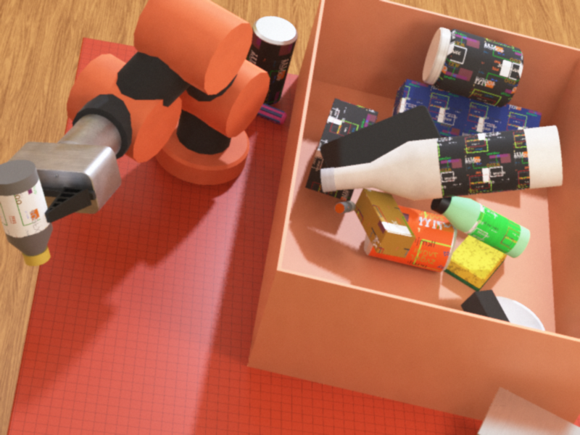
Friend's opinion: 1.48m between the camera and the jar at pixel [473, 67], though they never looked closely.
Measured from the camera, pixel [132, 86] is 1.61m away.
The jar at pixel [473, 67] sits 1.82m from the camera.
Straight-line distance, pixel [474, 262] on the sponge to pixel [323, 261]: 0.2m.
